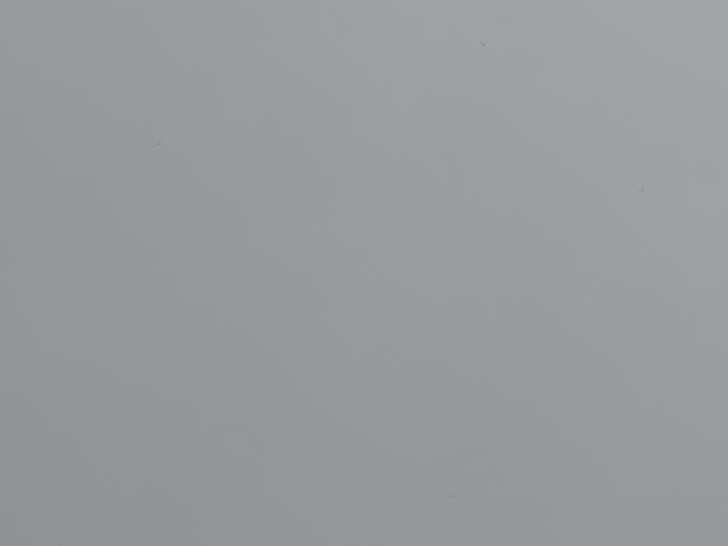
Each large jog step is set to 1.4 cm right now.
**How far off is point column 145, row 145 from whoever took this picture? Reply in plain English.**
The distance from the camera to point column 145, row 145 is 81.6 cm.

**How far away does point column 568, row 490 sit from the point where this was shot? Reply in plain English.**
Along the camera's viewing axis, point column 568, row 490 is 83.3 cm out.

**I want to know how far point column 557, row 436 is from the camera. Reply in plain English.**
The distance between the lens and point column 557, row 436 is 82.8 cm.

